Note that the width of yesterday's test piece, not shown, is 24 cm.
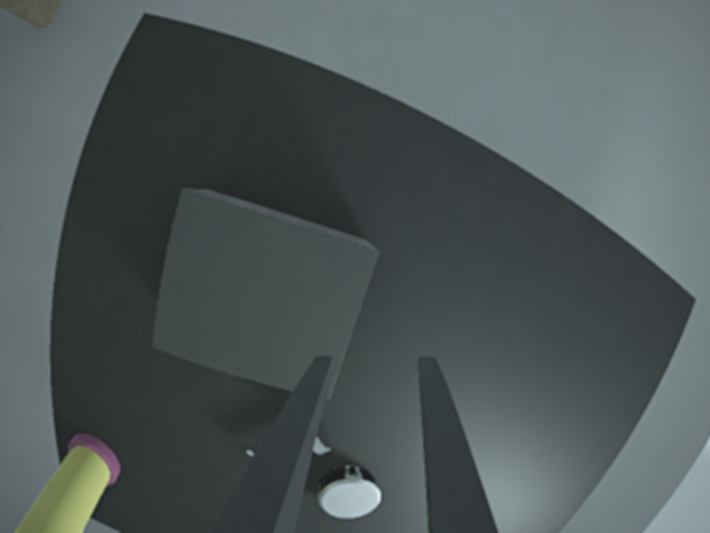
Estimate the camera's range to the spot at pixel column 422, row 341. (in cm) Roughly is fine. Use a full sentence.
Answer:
In camera coordinates, the spot at pixel column 422, row 341 has a depth of 41 cm.
